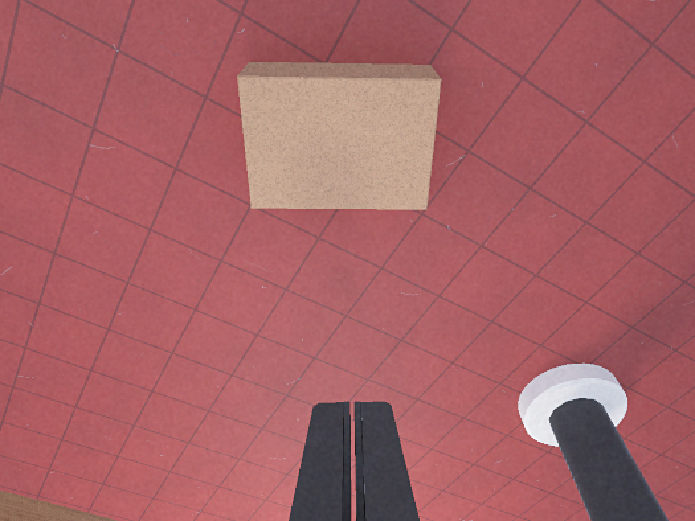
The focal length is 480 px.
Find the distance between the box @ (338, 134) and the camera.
26.1 cm.
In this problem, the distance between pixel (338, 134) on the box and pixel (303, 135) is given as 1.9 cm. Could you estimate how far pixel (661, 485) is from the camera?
52 cm.
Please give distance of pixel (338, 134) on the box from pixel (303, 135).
1.9 cm.
